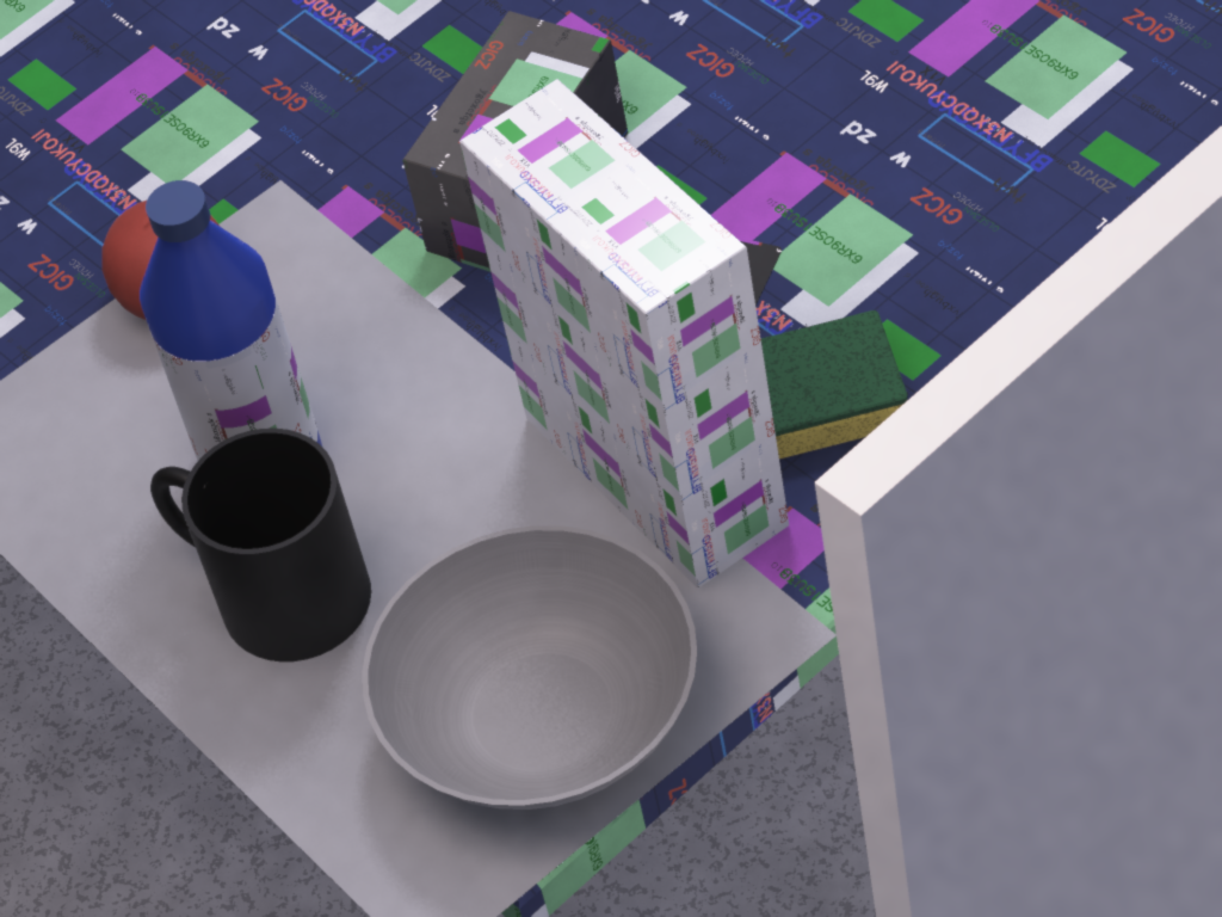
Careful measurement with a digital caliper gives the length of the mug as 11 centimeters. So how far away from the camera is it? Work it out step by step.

True span = 11.0 cm (your figure)
Endpoints: (224, 440), (320, 654)
Span in the image = √((320 - 224)² + (654 - 440)²) = 235 px
Focal length ≈ 3510 px
Distance from the camera = focal length × true span / span in the image = 3510 × 11.0 / 235 = 164.3 cm
